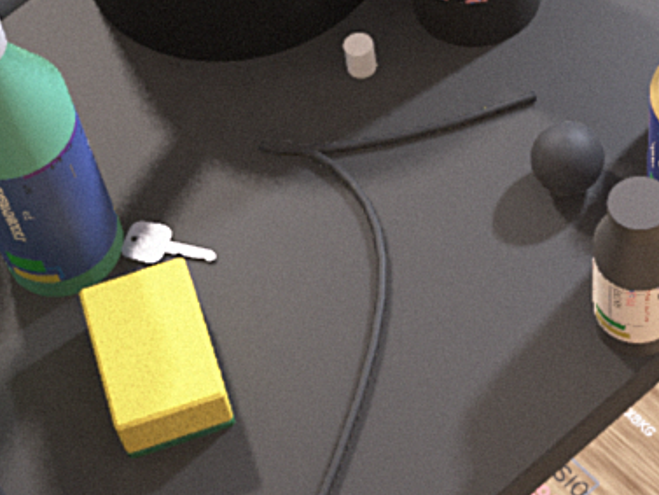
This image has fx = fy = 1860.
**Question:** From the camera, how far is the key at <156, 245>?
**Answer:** 102.1 centimeters

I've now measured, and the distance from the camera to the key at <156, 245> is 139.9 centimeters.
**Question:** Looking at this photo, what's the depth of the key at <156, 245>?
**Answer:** 139.9 centimeters

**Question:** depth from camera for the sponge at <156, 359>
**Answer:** 129.3 centimeters

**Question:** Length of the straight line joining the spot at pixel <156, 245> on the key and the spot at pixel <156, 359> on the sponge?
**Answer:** 13.2 centimeters

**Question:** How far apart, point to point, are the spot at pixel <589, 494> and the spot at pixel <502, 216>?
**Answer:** 88.7 centimeters

